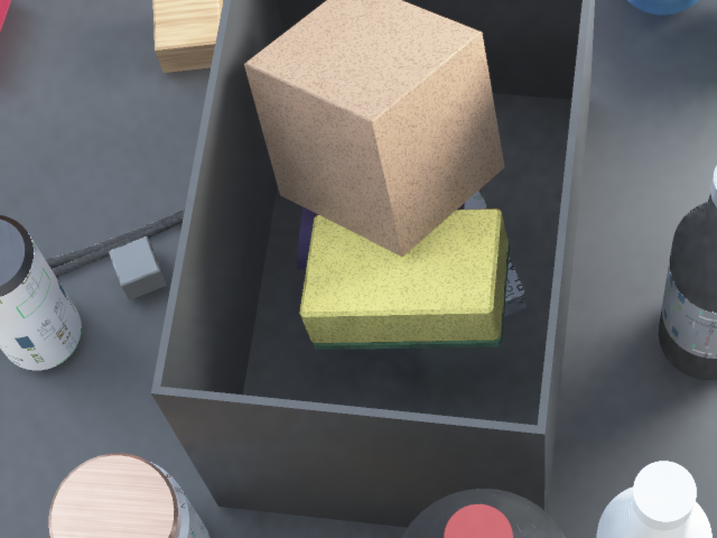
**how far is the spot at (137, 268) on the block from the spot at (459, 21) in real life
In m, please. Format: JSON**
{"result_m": 0.255}

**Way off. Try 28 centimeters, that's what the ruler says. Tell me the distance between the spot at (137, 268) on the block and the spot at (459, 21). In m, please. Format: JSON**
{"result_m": 0.28}

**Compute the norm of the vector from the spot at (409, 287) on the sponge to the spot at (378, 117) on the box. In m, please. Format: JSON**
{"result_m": 0.119}

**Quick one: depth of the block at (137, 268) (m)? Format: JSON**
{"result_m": 1.331}

